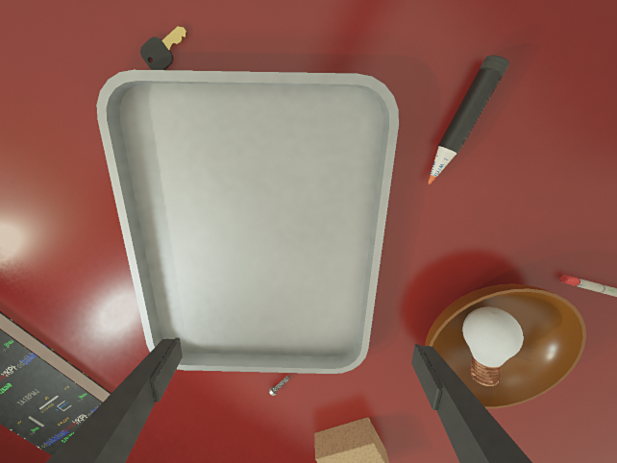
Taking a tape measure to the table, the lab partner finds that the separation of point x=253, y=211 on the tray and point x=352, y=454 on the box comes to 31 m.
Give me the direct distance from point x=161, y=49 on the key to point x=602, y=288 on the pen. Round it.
Approx. 45 cm
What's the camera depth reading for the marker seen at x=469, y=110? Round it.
Approx. 23 cm
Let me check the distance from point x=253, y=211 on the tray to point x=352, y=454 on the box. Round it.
Roughly 31 cm. The 31 m figure must have the wrong number or unit.
